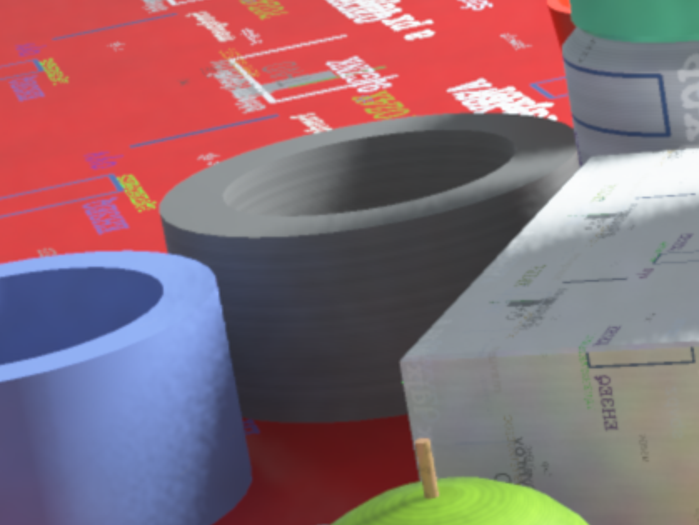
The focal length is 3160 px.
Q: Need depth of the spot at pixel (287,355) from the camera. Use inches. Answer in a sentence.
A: The spot at pixel (287,355) is at a depth of 30.4 inches.
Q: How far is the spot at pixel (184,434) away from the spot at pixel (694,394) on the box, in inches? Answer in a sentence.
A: From the spot at pixel (694,394) on the box to the spot at pixel (184,434) it is 7 inches.
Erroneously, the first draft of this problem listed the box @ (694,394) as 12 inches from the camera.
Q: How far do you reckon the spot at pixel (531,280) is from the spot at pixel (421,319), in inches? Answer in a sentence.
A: The straight-line distance between the spot at pixel (531,280) and the spot at pixel (421,319) is 6 inches.
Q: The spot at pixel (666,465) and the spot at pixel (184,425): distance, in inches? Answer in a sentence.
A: The straight-line distance between the spot at pixel (666,465) and the spot at pixel (184,425) is 6.7 inches.
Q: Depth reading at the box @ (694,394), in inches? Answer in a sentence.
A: The z-distance from the camera to the box @ (694,394) is 22.1 inches.
